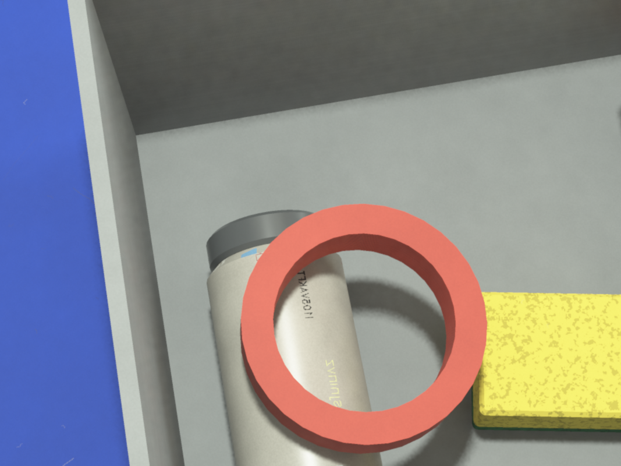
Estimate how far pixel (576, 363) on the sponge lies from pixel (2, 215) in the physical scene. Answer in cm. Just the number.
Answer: 28.9
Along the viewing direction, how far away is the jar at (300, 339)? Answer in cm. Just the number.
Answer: 57.1
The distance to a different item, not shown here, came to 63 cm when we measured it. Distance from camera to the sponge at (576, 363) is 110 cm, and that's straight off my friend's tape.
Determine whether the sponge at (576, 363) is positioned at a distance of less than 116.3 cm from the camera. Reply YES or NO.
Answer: YES
